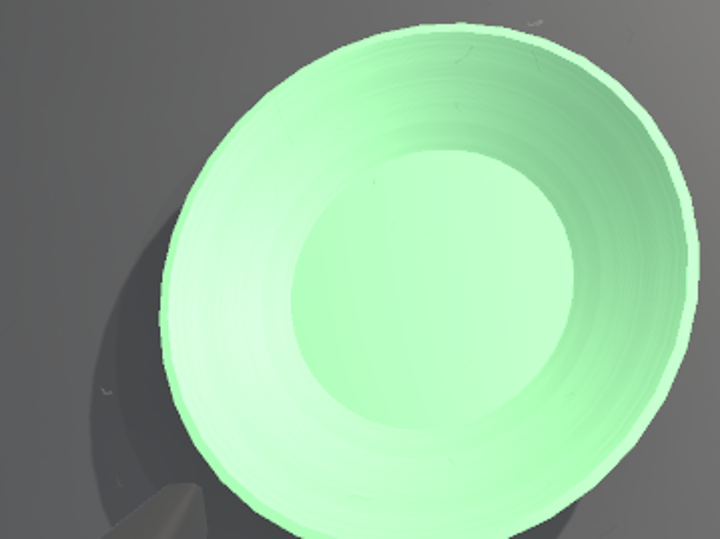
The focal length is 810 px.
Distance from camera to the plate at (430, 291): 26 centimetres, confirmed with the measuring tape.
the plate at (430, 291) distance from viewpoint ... 26 centimetres.
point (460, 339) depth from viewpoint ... 25.1 centimetres.
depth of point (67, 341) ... 30.9 centimetres.
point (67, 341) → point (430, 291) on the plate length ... 13.8 centimetres.
